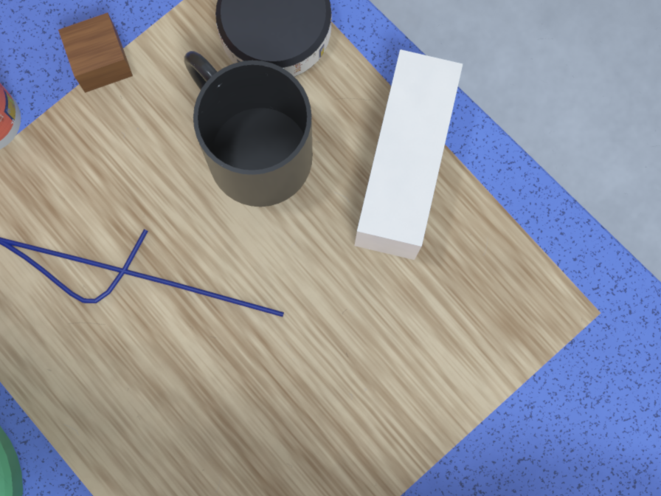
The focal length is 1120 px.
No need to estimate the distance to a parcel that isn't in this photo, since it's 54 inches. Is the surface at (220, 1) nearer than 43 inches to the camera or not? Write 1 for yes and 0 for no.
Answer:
1
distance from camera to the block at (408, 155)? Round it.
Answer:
30 inches from the camera.
